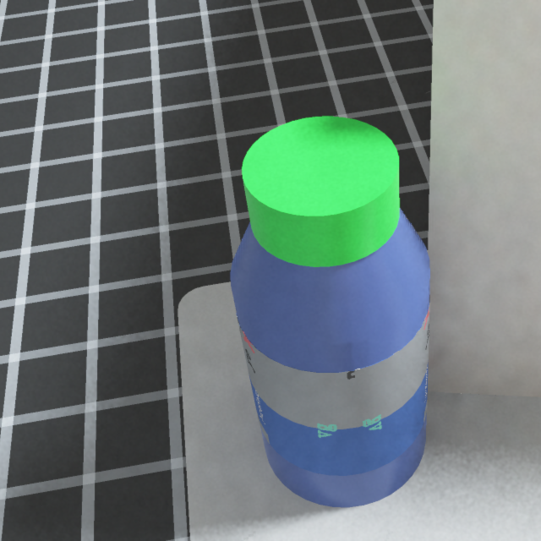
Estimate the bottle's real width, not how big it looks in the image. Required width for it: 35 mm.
40 mm
